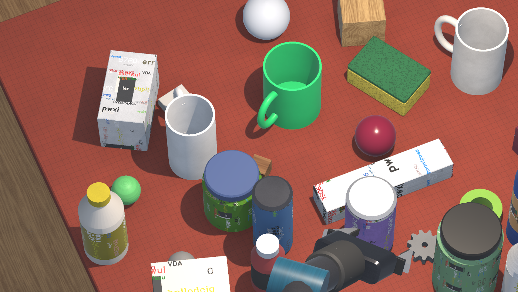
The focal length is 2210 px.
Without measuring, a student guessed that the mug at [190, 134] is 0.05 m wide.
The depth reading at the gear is 2.94 m.
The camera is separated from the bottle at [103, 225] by 2.86 m.
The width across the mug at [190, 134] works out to 0.07 m.
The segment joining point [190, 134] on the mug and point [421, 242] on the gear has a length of 0.35 m.
